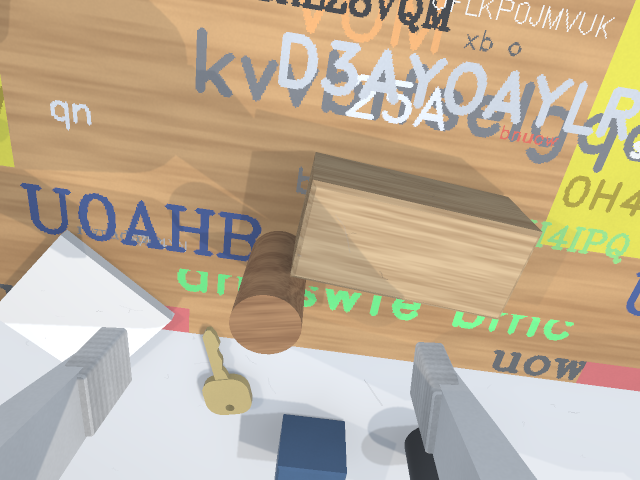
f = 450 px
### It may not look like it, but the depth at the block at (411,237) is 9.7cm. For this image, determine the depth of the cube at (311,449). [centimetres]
14.2cm

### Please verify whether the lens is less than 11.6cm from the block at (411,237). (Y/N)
Y

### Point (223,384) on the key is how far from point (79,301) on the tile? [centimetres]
4.9cm

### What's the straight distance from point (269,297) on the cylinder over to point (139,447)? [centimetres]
10.7cm

